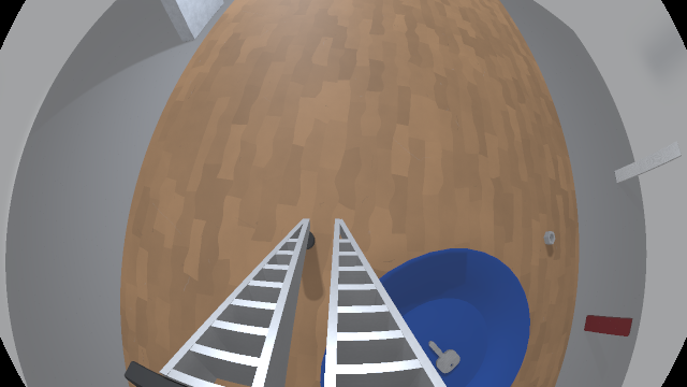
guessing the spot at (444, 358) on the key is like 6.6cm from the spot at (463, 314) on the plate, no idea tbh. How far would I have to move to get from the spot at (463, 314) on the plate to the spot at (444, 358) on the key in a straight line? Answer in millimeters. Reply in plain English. I get 48mm.
